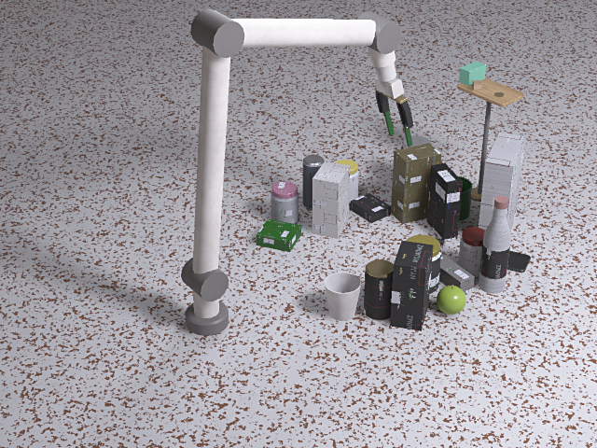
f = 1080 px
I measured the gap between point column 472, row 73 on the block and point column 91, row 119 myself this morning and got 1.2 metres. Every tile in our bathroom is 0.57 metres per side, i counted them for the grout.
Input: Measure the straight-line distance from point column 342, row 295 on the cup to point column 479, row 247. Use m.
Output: 0.37 metres
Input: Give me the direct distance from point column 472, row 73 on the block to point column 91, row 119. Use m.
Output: 1.2 metres
